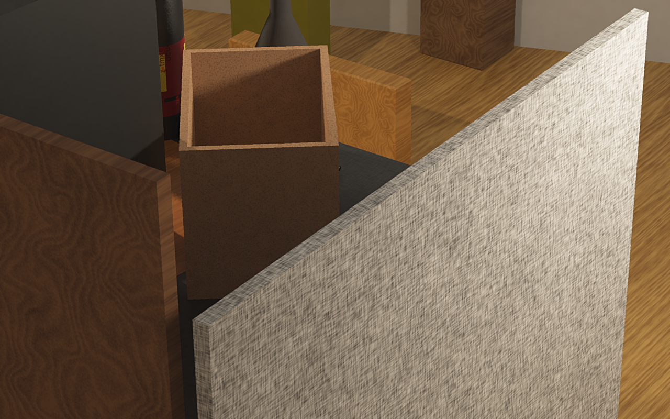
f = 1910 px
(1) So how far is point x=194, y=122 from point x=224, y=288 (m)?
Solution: 0.31 m
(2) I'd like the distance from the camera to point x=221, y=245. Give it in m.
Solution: 2.46 m
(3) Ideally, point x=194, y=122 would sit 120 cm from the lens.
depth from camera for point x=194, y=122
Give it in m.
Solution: 2.7 m
